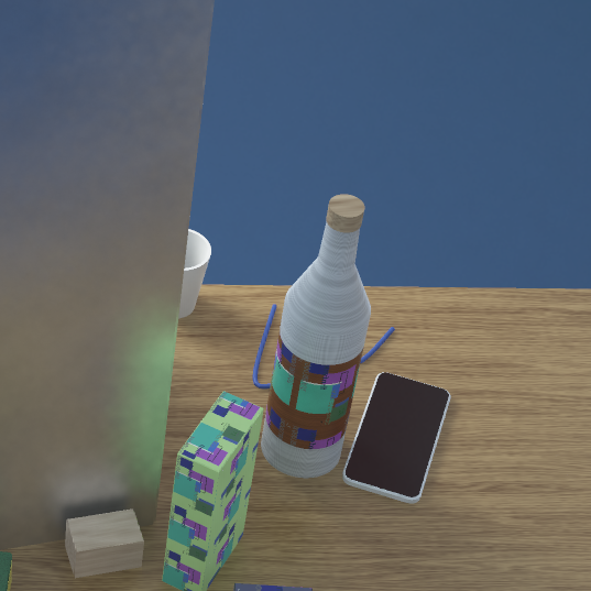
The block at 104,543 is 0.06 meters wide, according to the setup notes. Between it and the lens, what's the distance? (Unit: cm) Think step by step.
Actual span ≈ 6.0 cm, as given
Endpoints: (66, 549), (142, 537)
Span in the image = √((142 − 66)² + (549 − 537)²) = 77 px
Focal length ≈ 1770 px
Depth = focal length × actual span ÷ span in the image = 1770 × 6.0 ÷ 77 = 137.9 cm
